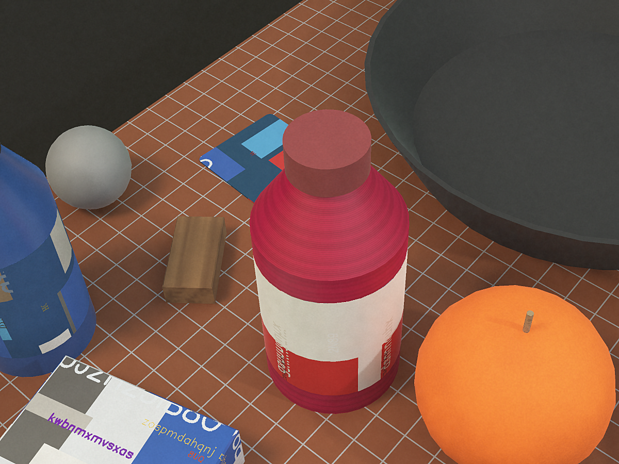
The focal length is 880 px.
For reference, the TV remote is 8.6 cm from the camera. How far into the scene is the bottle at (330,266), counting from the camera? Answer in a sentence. It's roughly 30.3 cm from the lens.
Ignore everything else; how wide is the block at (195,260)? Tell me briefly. Just about 2.5 cm.
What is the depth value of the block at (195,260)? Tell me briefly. Depth: 41.5 cm.
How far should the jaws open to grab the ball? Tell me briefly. Around 4.2 cm across.
